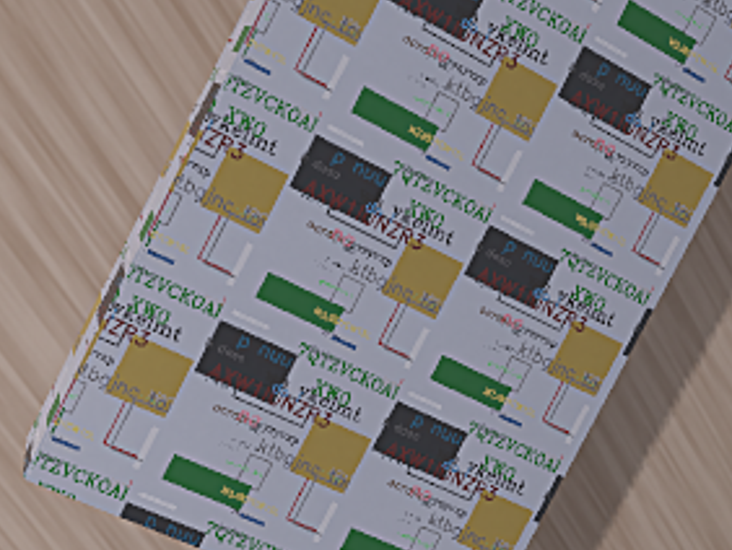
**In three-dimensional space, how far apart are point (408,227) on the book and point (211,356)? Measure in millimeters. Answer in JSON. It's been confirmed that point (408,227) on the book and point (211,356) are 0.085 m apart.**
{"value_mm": 85}

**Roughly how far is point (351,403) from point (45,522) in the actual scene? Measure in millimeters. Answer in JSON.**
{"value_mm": 133}

